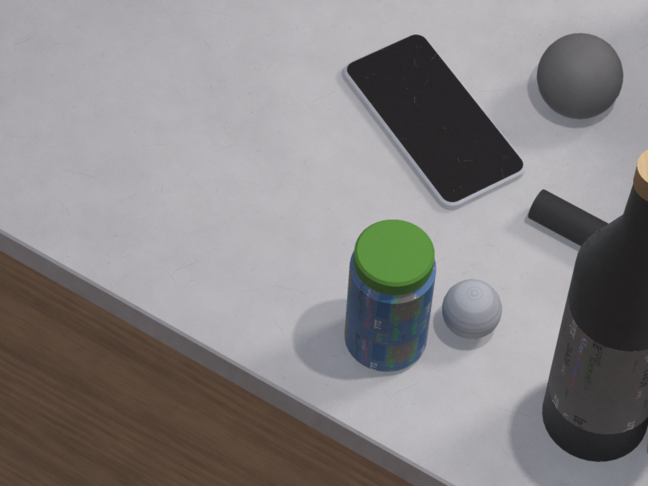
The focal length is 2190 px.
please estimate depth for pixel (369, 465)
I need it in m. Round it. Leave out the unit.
2.3
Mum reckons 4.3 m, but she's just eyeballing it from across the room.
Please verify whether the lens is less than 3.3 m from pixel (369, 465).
Yes.
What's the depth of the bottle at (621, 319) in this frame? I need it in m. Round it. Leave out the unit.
1.4
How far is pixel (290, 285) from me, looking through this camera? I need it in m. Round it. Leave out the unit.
1.6
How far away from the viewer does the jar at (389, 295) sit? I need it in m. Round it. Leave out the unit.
1.5
